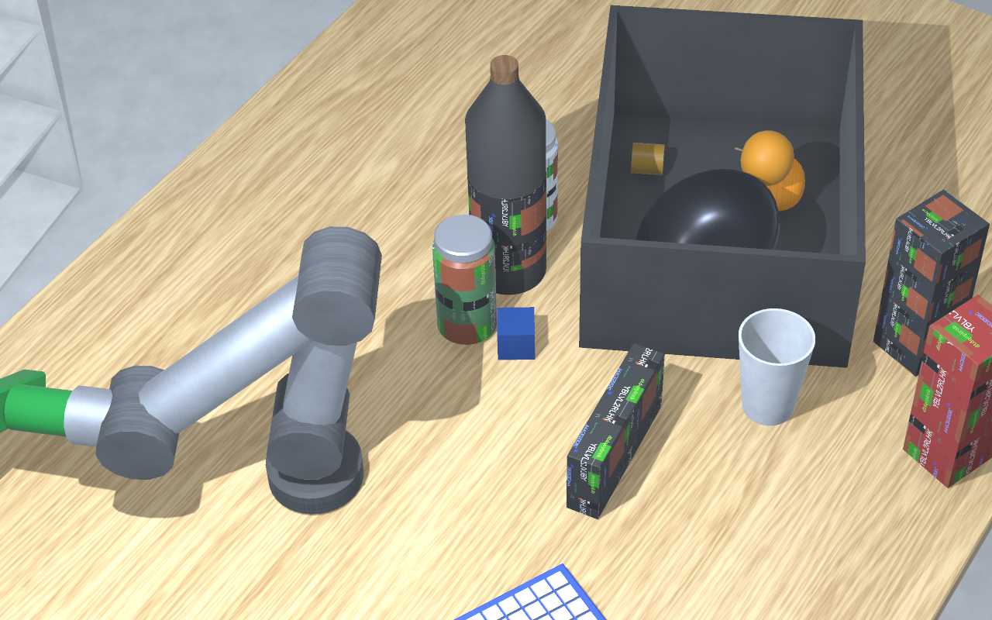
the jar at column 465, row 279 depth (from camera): 2.12 meters
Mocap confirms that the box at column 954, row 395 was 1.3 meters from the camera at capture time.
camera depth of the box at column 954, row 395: 1.3 meters
